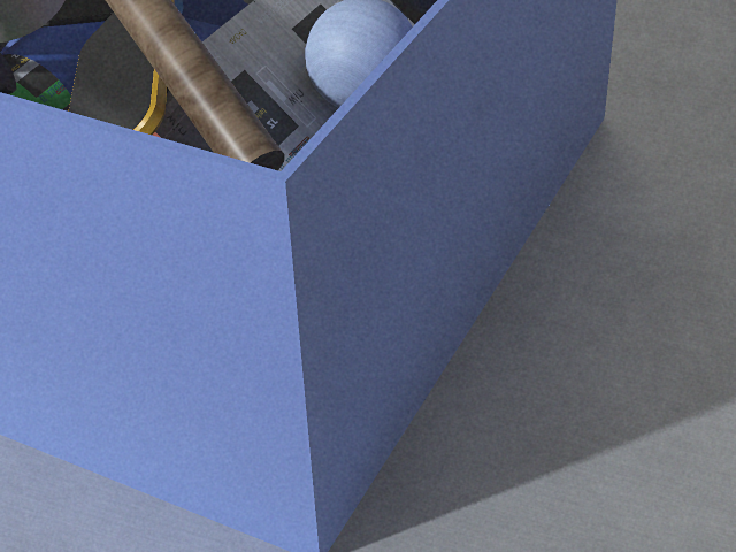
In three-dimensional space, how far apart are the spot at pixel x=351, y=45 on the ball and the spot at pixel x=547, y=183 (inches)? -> 8.3 in
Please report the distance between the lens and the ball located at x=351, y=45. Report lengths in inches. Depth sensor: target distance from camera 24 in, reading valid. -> 24 in
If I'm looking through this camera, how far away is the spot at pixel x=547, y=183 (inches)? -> 30.6 in
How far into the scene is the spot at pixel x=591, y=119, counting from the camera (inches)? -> 32.7 in
